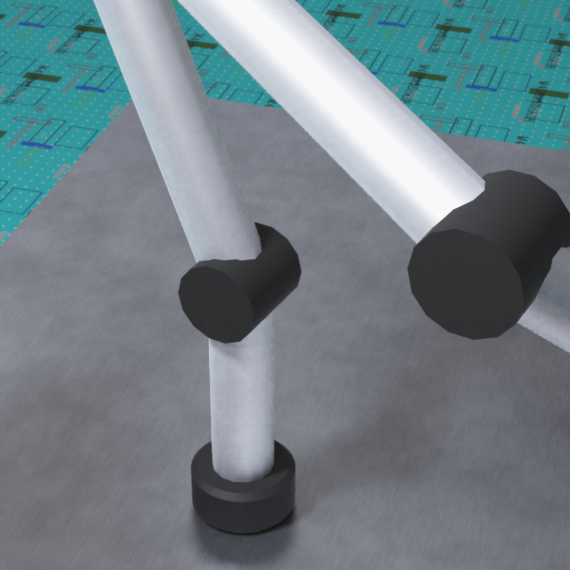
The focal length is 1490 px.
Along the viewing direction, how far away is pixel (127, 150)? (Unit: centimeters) Roughly 143.5 cm
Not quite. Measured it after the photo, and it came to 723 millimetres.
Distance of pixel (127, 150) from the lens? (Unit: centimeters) 72.3 cm
